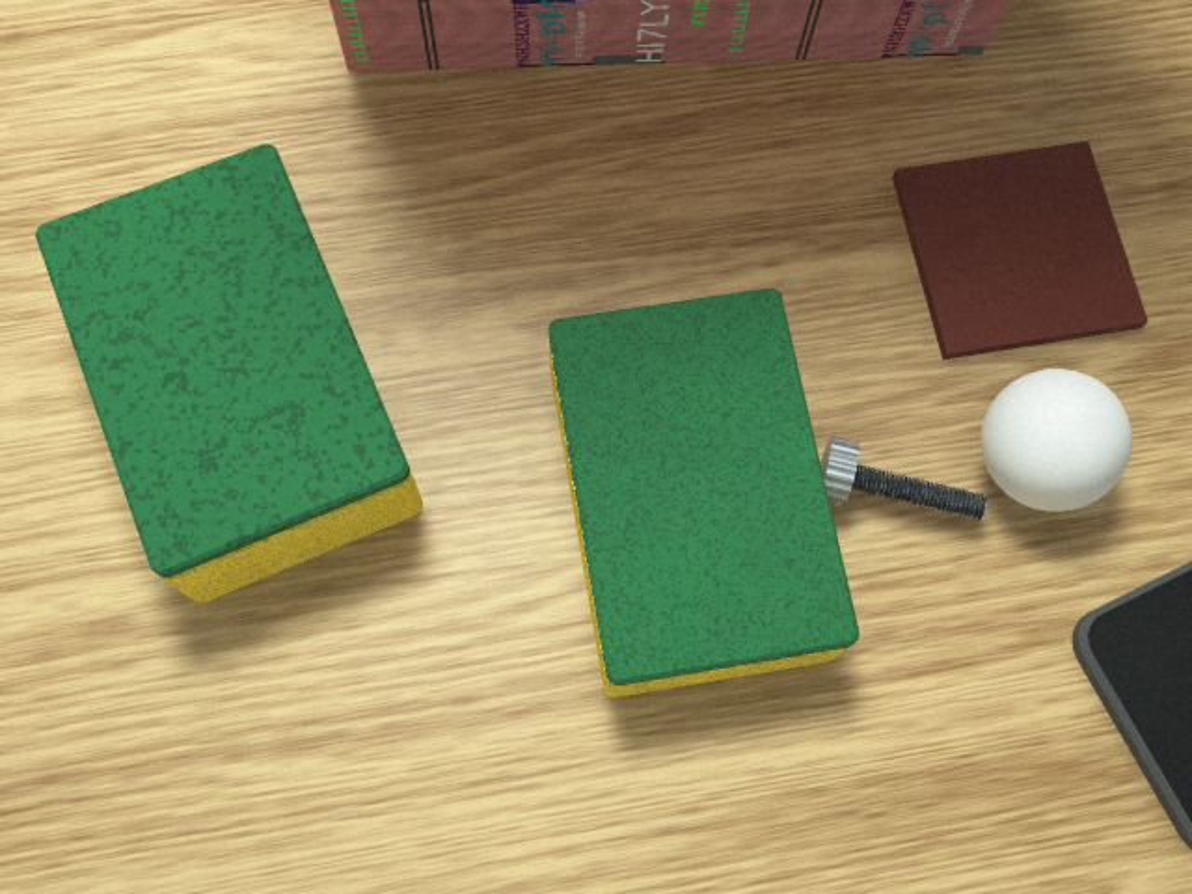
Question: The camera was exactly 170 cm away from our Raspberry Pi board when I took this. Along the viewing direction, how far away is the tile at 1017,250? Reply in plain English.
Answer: The camera sees the tile at 1017,250 at a depth of 39.5 cm.

